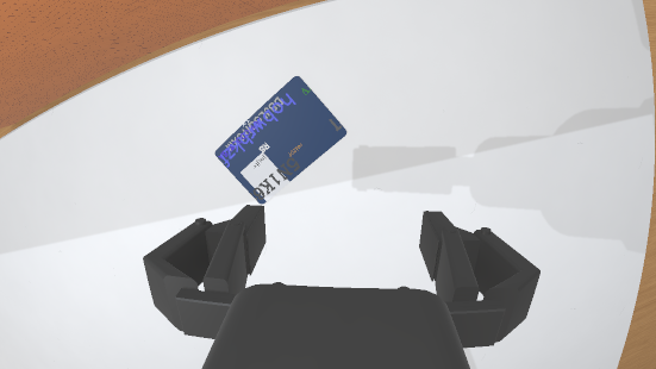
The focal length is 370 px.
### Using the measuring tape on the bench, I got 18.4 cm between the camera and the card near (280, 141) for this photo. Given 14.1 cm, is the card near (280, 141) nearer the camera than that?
Nope.

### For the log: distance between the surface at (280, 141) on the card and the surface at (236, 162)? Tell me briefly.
It comes to 2.7 cm.

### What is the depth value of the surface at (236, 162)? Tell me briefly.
19 cm.

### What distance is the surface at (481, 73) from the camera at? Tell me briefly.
16.5 cm.

